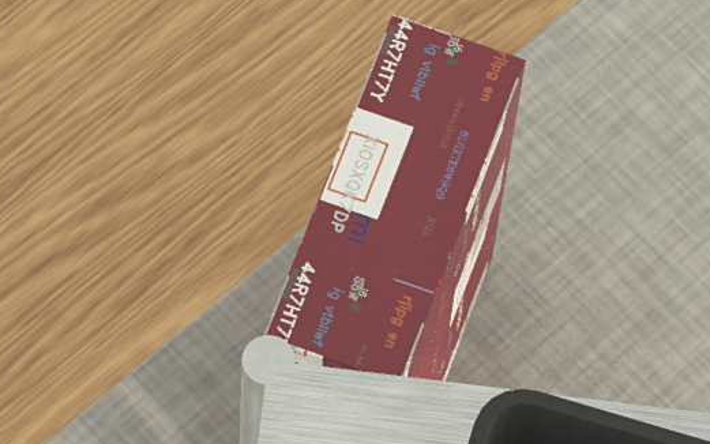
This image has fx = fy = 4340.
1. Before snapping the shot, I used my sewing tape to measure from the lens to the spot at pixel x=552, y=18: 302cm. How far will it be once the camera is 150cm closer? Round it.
152cm
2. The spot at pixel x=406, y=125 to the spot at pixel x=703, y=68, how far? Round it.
about 30cm
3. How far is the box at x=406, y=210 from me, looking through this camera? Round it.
about 182cm
